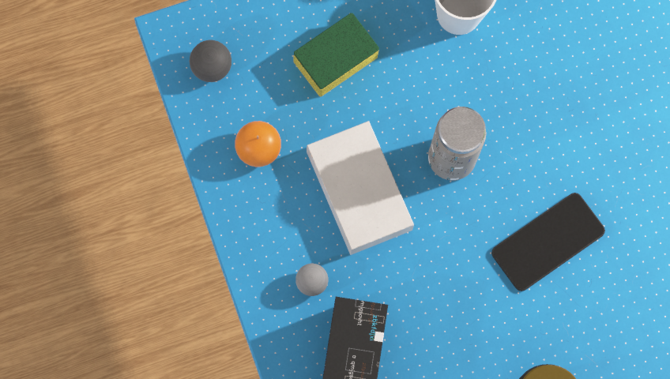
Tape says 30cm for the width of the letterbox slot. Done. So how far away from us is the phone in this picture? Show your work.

Actual size ~ 6.9 cm
Opposite edges: (533, 220), (563, 263)
Size in the image = sqrt((563 - 533)**2 + (263 - 220)**2) = 52 px
Focal length ~ 1940 px
Distance from the camera = focal length * actual size / size in the image = 1940 * 6.9 / 52 = 257.4 cm
